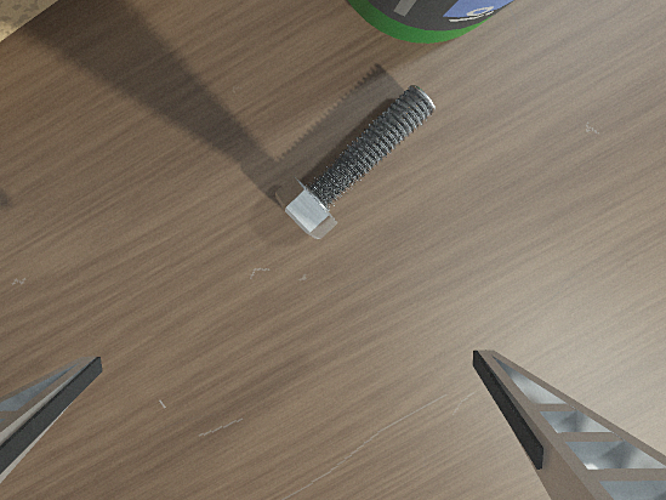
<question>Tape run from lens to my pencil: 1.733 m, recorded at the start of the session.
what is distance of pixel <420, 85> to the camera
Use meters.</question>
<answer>0.146 m</answer>
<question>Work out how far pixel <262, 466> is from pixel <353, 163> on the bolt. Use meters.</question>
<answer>0.122 m</answer>
